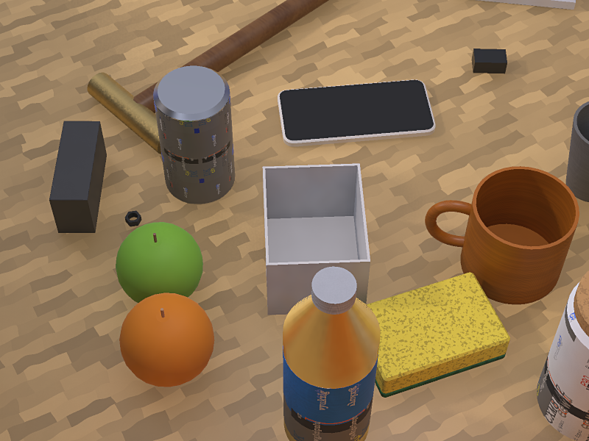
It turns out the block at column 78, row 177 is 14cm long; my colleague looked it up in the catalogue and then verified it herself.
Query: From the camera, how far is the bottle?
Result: 98.7cm
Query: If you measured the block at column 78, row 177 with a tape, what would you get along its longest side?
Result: 14cm
